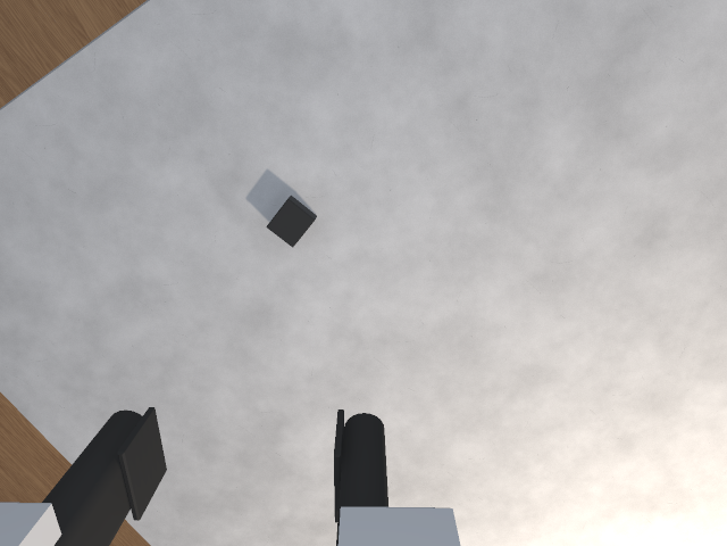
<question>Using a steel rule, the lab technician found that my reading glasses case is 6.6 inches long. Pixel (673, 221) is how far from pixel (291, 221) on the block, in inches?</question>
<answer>Pixel (291, 221) on the block and pixel (673, 221) are 13.5 inches apart.</answer>
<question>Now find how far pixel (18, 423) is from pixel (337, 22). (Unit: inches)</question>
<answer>Taking depth into account, pixel (337, 22) and pixel (18, 423) are 61.8 inches apart.</answer>
